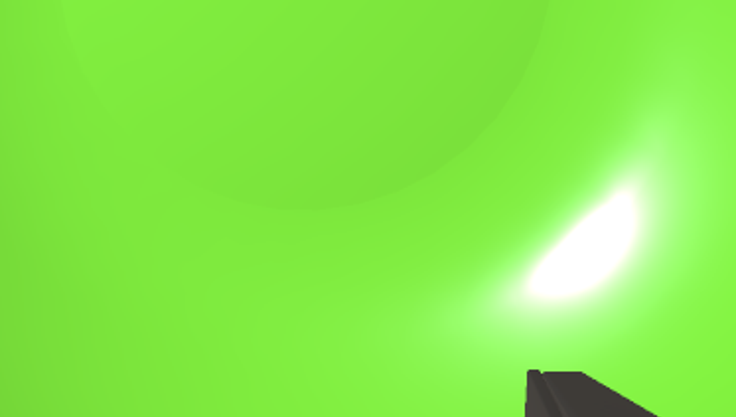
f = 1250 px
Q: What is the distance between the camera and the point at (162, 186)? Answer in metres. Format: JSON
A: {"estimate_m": 0.204}
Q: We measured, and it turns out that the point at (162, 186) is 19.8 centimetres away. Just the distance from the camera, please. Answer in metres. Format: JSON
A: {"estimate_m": 0.198}
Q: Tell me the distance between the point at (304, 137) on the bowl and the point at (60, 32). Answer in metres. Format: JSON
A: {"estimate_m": 0.041}
